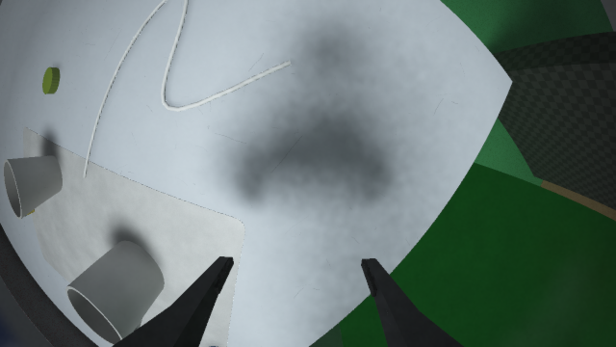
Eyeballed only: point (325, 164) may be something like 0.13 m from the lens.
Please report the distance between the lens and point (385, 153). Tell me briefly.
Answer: In camera coordinates, point (385, 153) has a depth of 0.172 m.
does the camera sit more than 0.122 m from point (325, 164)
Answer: yep
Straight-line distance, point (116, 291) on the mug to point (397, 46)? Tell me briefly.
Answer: A straight line from point (116, 291) on the mug to point (397, 46) would be 0.32 m long.
